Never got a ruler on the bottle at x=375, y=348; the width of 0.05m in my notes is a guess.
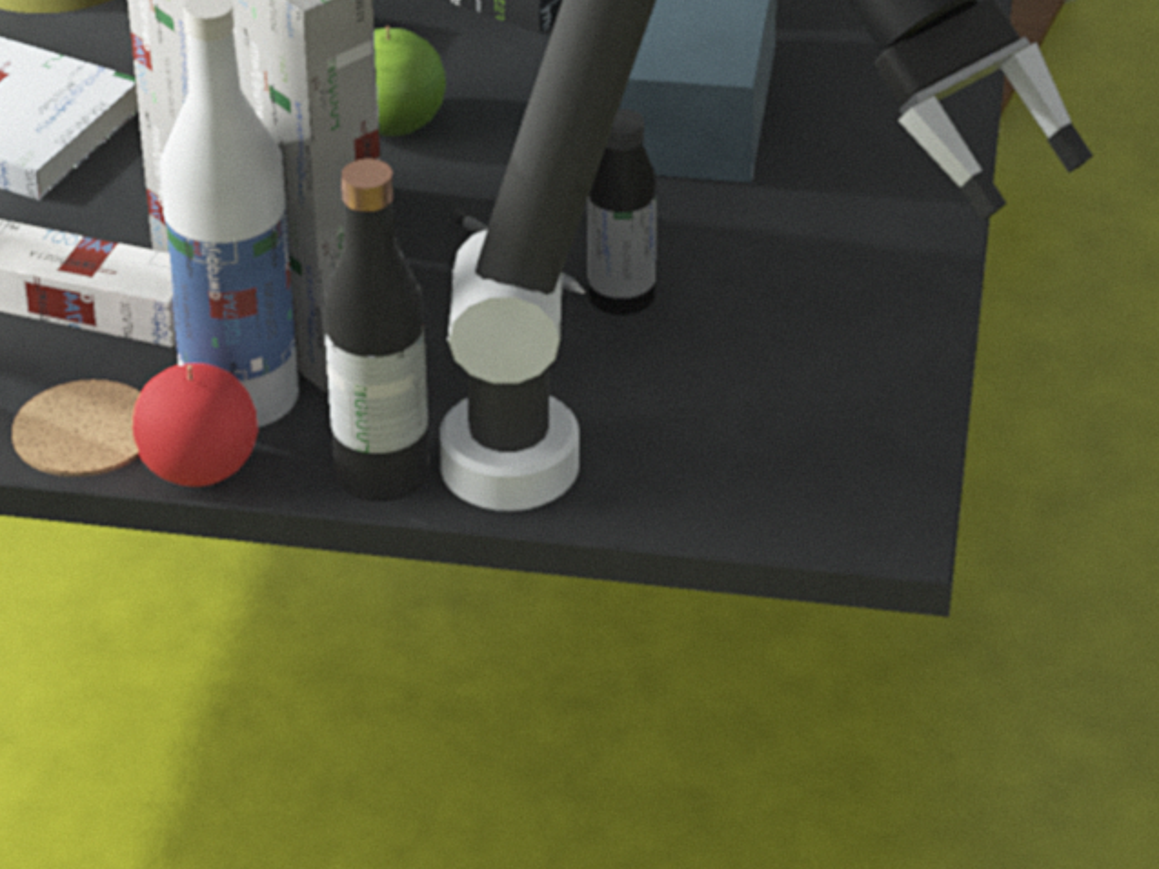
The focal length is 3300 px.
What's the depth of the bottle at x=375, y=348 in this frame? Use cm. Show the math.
Actual size ≈ 5.9 cm
Edges: (326, 333), (422, 328)
Size in pixels = √((422 - 326)² + (333 - 328)²) = 96 px
Depth = focal length · actual size / size in pixels = 3300 · 5.9 / 96 = 202.8 cm
